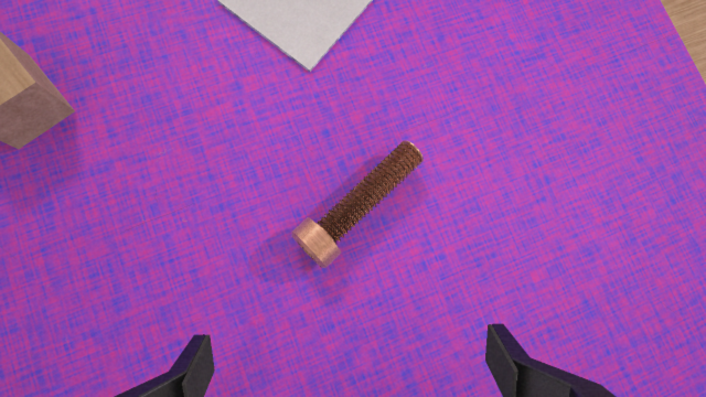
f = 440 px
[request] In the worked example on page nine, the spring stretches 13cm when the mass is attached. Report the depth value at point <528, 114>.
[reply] approx. 32.4cm
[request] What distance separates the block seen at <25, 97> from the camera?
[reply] approx. 25.1cm
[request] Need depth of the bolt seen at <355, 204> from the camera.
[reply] approx. 27.3cm
